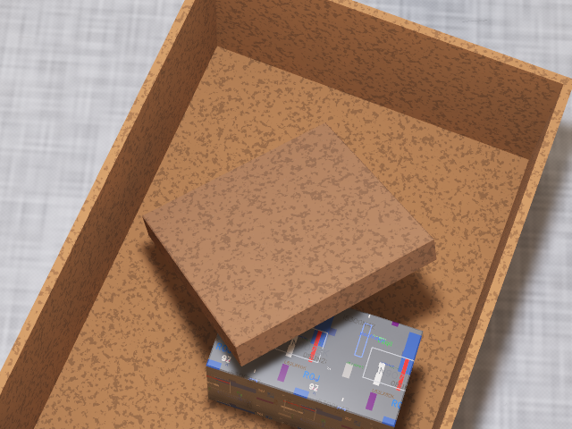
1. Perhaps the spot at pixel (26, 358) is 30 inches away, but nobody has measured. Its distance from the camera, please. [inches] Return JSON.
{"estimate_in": 33.2}
